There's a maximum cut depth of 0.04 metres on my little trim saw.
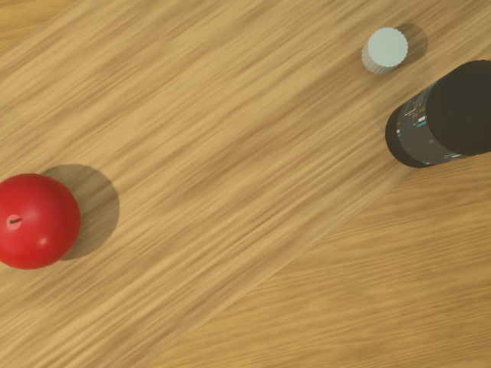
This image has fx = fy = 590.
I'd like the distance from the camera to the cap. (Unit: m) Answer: 0.495 metres.
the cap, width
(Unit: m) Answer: 0.038 metres.
